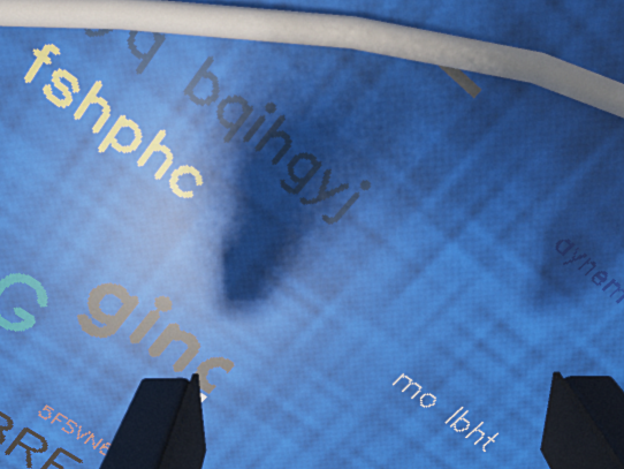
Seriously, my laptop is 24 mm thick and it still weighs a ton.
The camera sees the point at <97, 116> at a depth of 122 mm.
